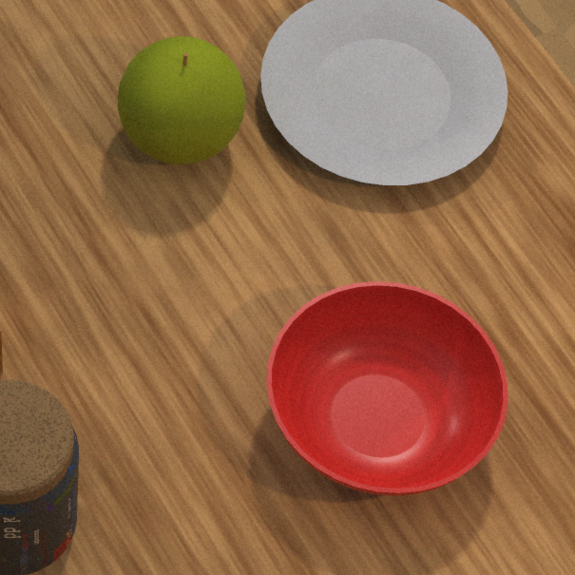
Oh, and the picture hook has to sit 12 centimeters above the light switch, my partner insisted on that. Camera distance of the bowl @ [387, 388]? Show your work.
True size: about 14.5 cm
Edge pixels: (274, 343), (499, 433)
Size in the image = sqrt((499 - 274)^2 + (433 - 343)^2) = 242 px
Focal length: about 2100 px
Depth = focal length * true size / size in the image = 2100 * 14.5 / 242 = 125.8 cm
